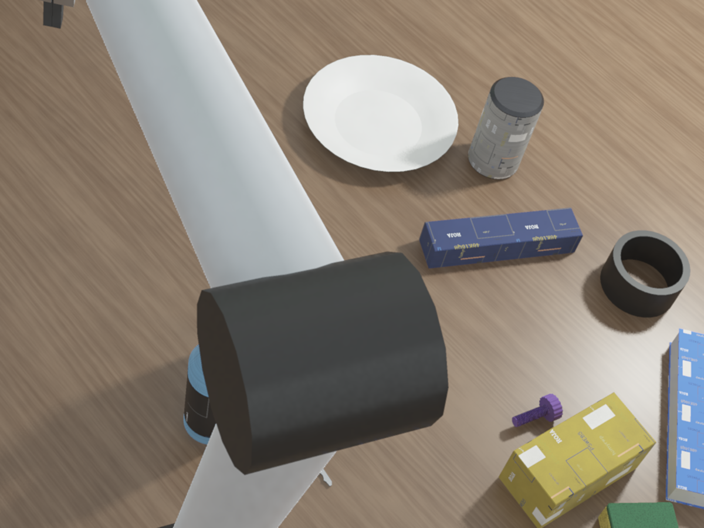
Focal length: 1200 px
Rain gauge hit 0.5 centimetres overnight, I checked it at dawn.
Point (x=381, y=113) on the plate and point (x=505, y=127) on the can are 18.4 centimetres apart.
